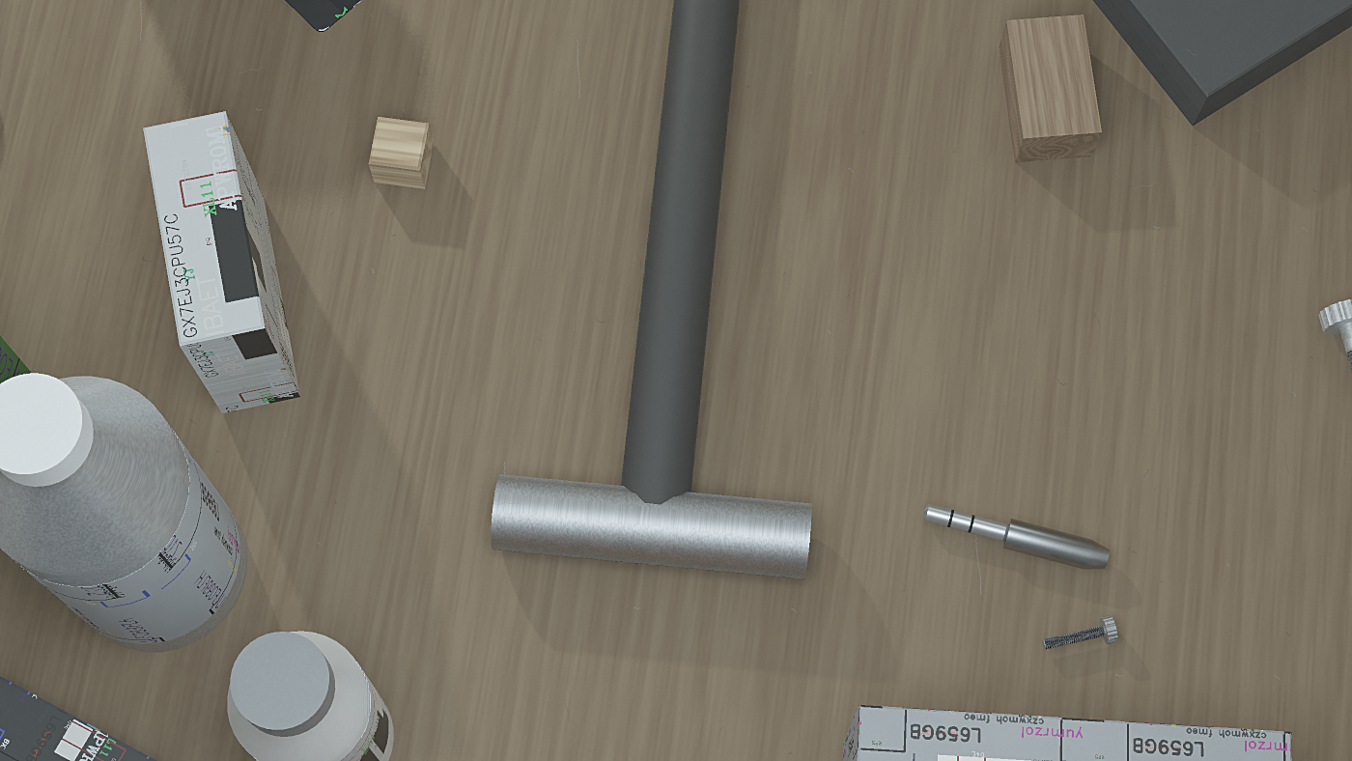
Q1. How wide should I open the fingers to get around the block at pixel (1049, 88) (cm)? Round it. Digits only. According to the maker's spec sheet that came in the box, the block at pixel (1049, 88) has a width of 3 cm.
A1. 3

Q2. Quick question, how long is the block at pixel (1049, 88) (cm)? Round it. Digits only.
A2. 5

